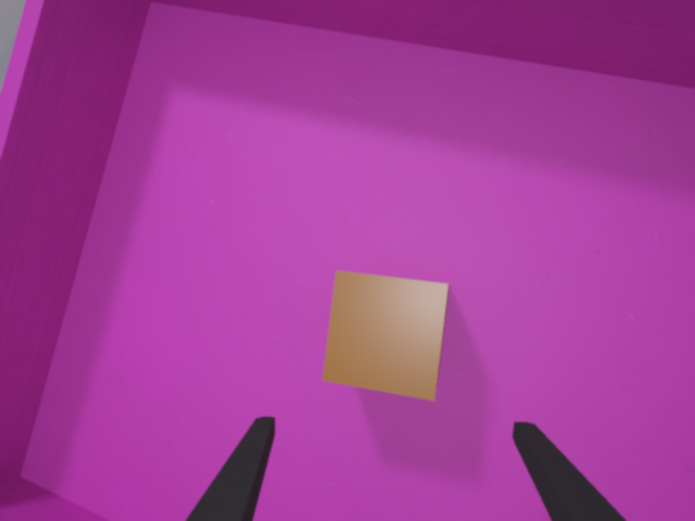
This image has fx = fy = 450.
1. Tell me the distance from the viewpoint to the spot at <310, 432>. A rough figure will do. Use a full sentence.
The camera is separated from the spot at <310, 432> by 15 centimeters.
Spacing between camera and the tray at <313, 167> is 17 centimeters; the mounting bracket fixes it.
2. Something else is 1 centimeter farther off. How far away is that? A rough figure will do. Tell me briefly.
That would be 18 centimeters.
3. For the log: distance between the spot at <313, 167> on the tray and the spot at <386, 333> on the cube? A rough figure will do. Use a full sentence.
In the real scene, the spot at <313, 167> on the tray and the spot at <386, 333> on the cube are separated by 7 centimeters, point to point.
